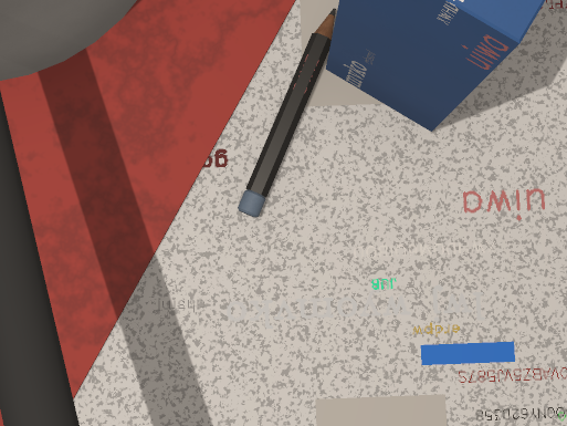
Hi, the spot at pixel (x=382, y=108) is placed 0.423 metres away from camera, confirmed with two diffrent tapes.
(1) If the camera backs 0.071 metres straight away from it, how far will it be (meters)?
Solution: 0.494
